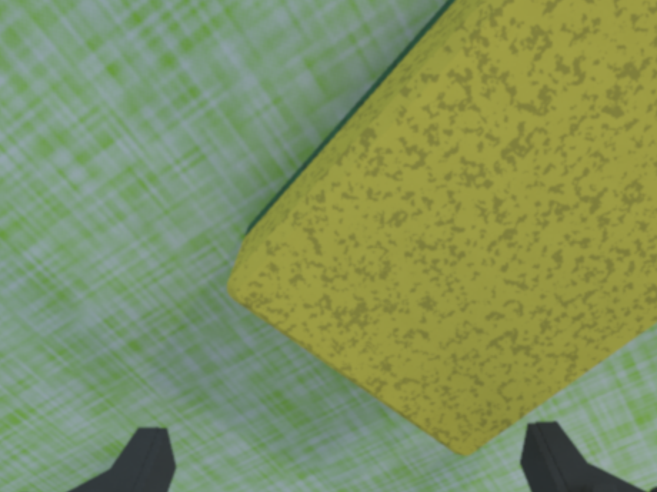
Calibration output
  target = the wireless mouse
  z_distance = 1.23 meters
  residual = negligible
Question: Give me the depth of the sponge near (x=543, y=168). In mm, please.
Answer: 76 mm.

